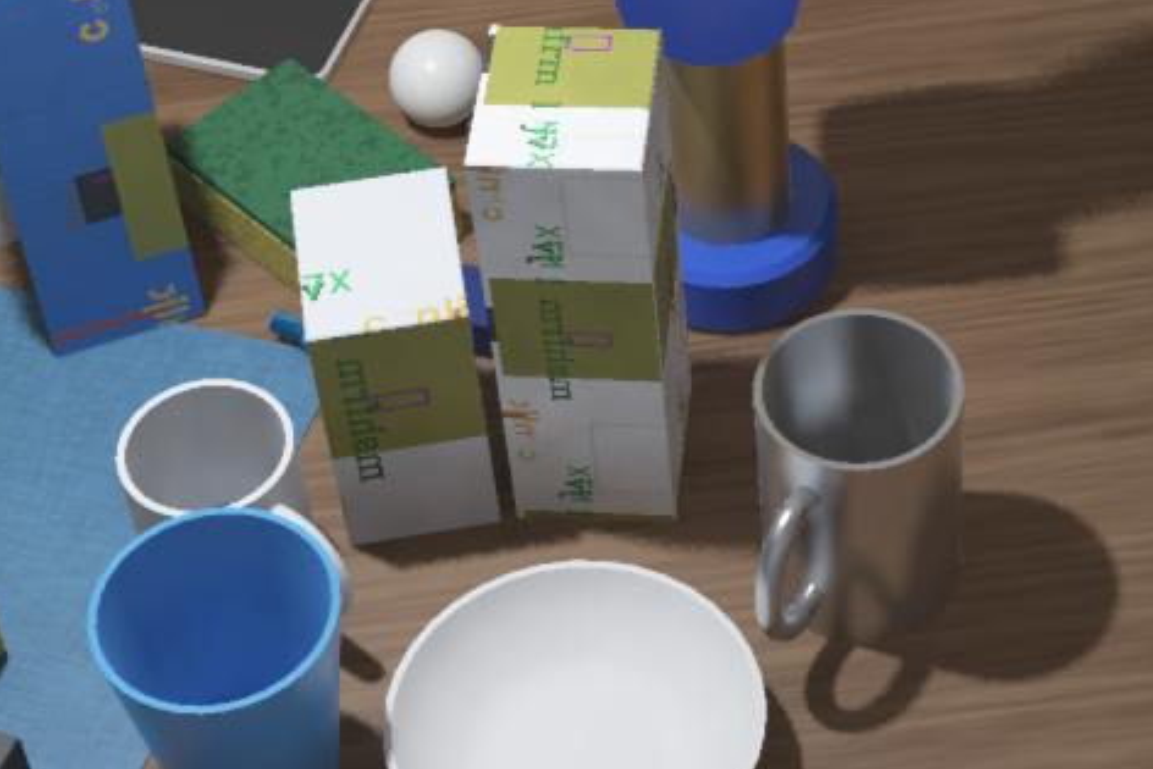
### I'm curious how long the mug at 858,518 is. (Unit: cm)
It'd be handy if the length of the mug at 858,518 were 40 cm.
12.9 cm.

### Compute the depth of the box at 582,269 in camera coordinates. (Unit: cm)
119.1 cm.

